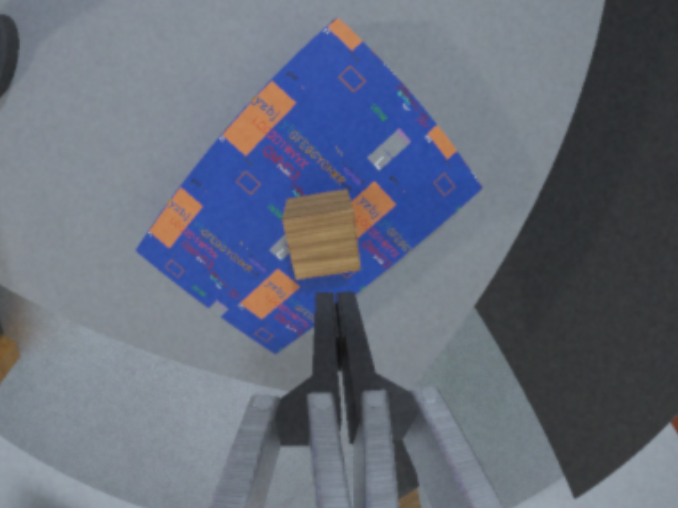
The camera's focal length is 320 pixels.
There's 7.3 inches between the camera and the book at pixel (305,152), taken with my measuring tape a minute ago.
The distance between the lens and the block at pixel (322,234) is 6.7 inches.
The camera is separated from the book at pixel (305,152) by 7.3 inches.
